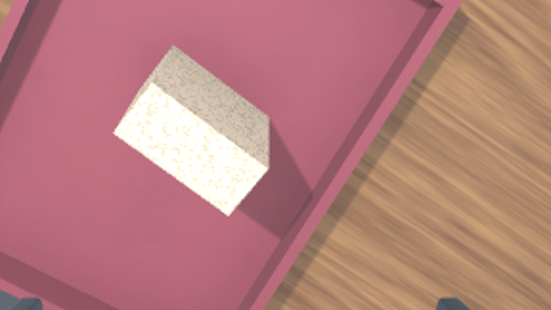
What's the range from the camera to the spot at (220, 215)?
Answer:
486 millimetres
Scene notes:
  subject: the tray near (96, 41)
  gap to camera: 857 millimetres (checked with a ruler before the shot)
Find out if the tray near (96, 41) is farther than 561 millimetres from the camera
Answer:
yes
